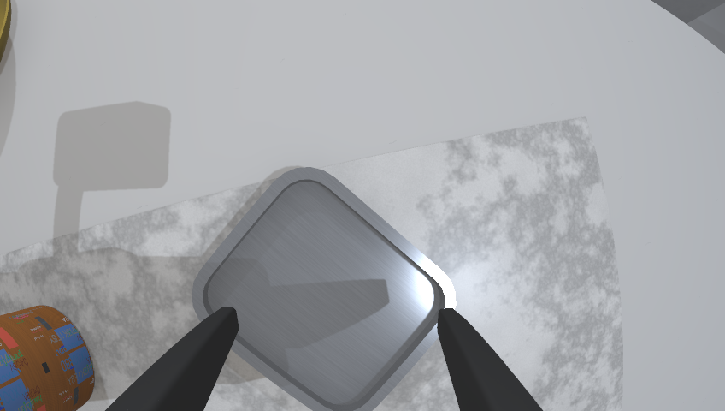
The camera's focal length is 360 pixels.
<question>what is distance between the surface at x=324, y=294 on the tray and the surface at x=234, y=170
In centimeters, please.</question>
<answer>7.6 cm</answer>
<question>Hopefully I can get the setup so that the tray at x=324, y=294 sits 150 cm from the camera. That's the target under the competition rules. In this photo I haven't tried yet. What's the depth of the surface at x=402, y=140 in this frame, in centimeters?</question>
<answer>18.4 cm</answer>
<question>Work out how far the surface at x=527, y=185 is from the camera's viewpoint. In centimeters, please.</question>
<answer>19.1 cm</answer>
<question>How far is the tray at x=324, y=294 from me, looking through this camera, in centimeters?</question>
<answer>17 cm</answer>
